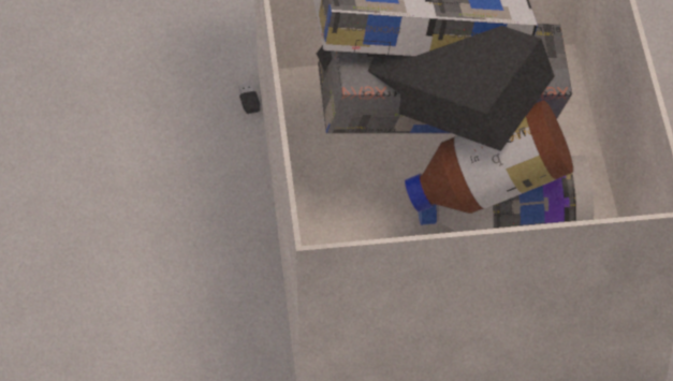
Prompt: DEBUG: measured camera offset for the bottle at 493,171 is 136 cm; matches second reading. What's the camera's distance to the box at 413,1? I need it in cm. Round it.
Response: about 136 cm

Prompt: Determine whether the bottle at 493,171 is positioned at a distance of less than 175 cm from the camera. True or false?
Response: true

